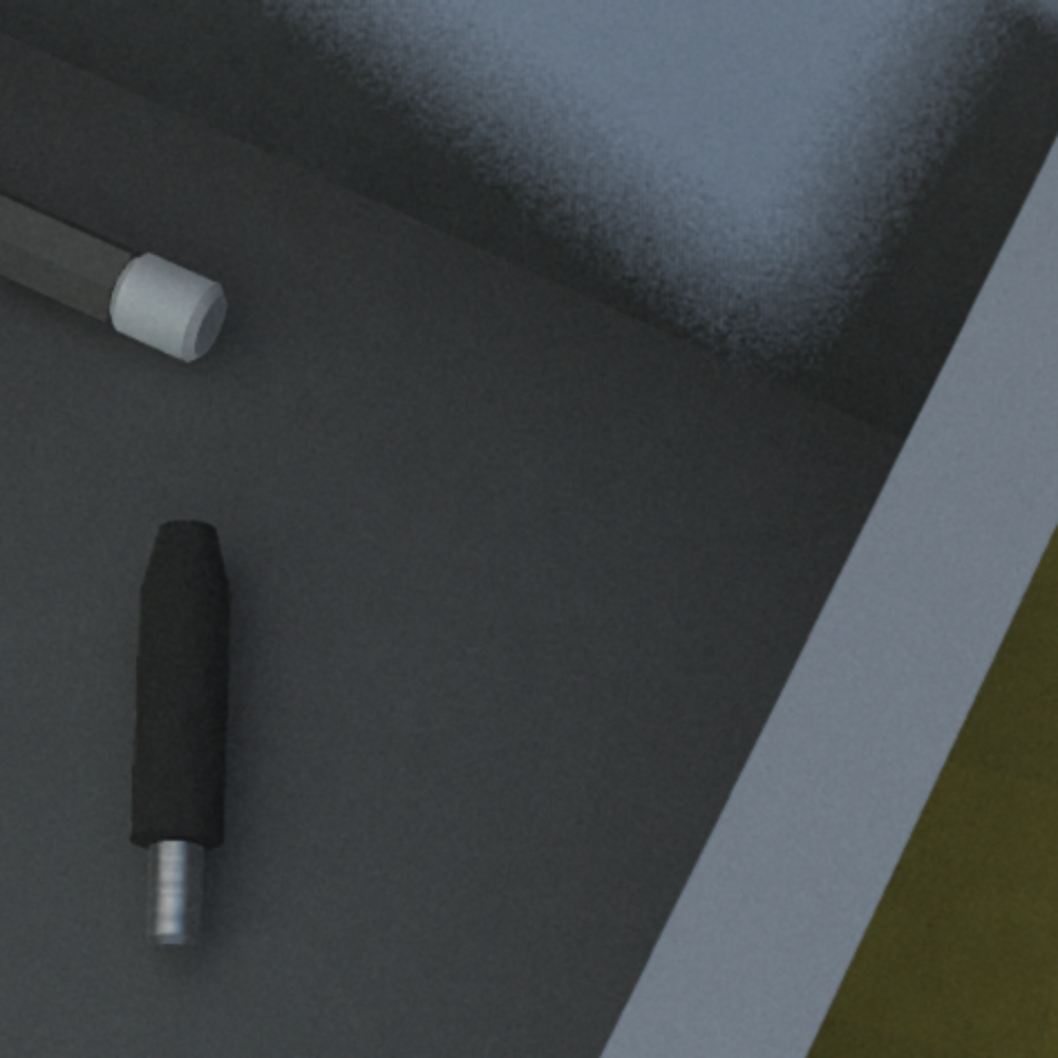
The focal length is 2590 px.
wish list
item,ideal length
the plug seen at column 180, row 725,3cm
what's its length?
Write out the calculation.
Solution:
Distance from the camera ≈ 25.8 cm
Edges: (173, 952), (186, 520)
Apparent size = sqrt((186 - 173)^2 + (952 - 520)^2) = 432 px
Actual size = distance from the camera * apparent size / focal length = 25.8 * 432 / 2590 = 4.3 cm
